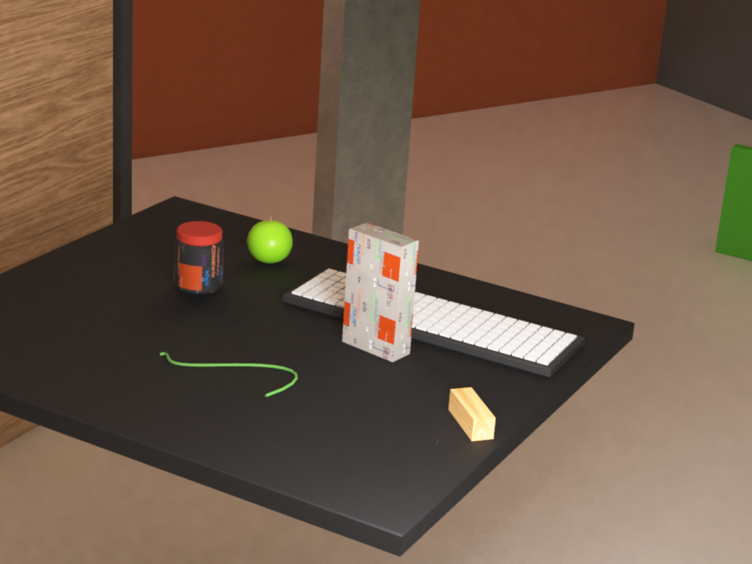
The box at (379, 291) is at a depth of 2.2 m.
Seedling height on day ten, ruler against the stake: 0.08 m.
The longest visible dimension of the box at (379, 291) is 0.18 m.
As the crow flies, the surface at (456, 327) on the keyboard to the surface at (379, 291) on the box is 0.16 m.
